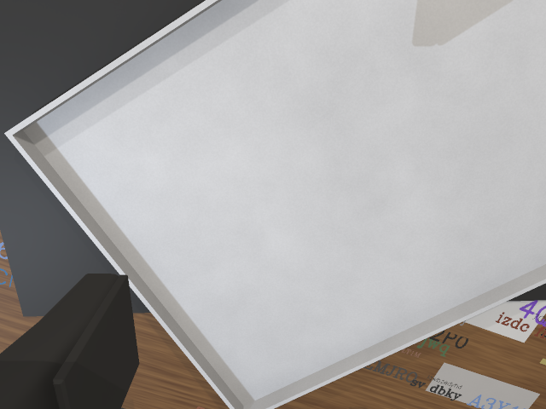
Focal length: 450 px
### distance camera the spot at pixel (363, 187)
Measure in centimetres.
19.6 centimeters

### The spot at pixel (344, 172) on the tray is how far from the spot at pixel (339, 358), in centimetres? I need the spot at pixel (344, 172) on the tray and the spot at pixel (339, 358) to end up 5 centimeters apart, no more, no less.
10 centimeters

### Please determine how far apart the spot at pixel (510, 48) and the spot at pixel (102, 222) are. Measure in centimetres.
18.4 centimeters

